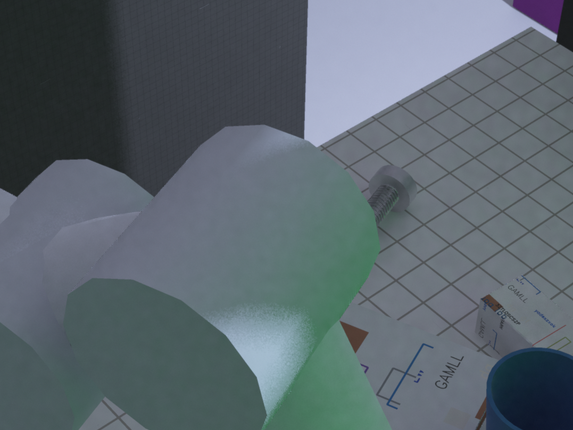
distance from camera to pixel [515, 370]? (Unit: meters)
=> about 0.885 m
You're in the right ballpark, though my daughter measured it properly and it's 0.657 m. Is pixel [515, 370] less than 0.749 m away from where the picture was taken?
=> yes
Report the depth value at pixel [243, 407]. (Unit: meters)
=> about 0.422 m
